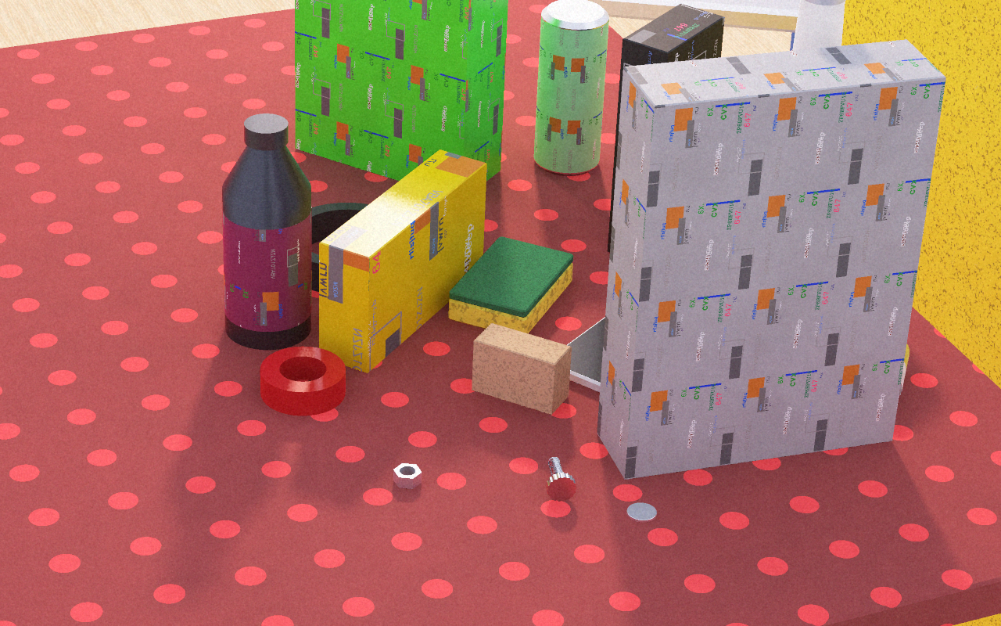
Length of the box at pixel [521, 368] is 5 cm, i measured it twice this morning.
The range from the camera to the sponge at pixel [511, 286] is 130 cm.
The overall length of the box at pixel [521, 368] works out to 5 cm.
